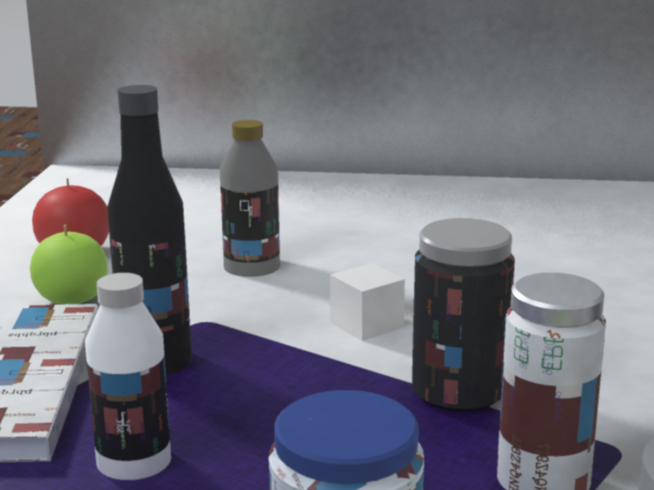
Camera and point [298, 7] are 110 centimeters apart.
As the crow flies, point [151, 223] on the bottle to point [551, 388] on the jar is 27 centimeters.
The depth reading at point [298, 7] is 110 centimeters.
